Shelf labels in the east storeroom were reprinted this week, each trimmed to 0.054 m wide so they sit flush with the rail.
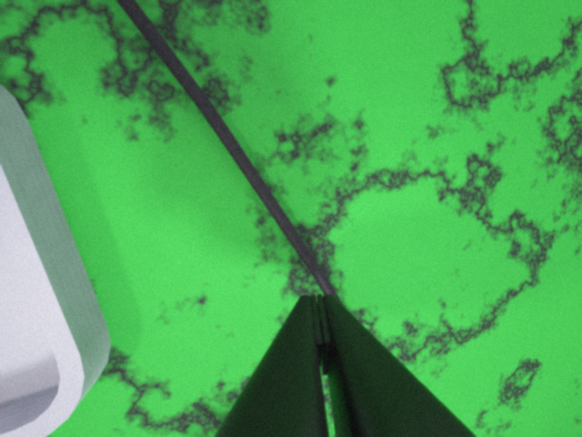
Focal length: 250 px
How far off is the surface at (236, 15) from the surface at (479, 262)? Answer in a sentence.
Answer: The straight-line distance between the surface at (479, 262) and the surface at (236, 15) is 0.164 m.
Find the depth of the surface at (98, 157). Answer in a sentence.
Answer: The camera depth at the surface at (98, 157) is 0.095 m.
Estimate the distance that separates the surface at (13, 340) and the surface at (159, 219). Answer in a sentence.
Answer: The vector from the surface at (13, 340) to the surface at (159, 219) has a length of 0.07 m.
